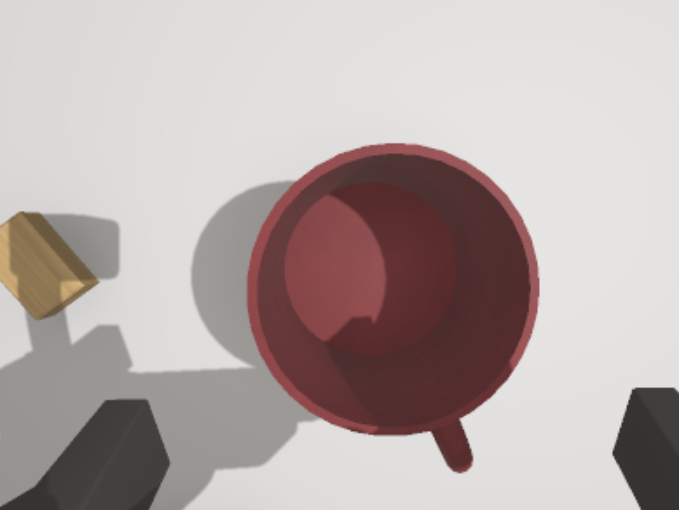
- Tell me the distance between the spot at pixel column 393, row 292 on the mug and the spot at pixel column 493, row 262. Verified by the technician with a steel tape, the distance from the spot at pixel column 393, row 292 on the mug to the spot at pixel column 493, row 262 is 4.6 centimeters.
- I get 4.6 centimeters.
